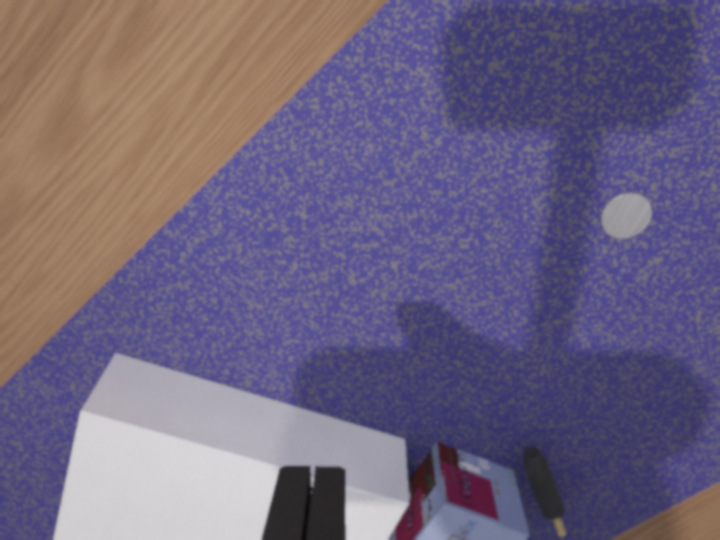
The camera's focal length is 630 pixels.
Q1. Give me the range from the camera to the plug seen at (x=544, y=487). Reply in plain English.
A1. Roughly 0.287 m from the viewpoint.

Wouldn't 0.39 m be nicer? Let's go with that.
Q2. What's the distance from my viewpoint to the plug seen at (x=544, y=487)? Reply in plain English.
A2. About 0.287 m from the camera.

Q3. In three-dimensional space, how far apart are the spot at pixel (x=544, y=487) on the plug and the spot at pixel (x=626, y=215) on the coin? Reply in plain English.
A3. 0.131 m or so.

